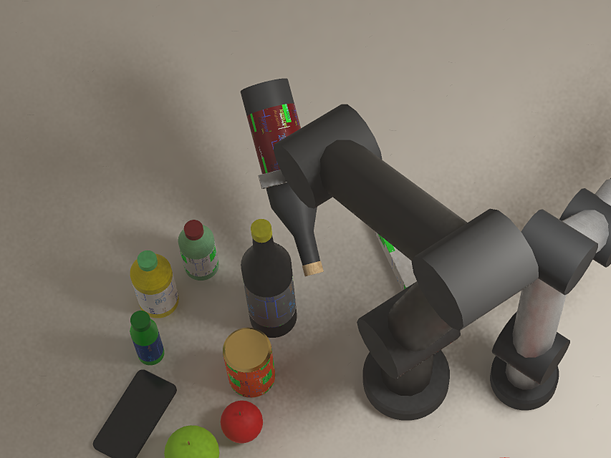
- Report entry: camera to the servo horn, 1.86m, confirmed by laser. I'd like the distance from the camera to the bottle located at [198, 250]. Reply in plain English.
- The bottle located at [198, 250] sits about 2.36m away.
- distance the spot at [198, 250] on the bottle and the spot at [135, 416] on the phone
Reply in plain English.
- Approximately 0.28m.
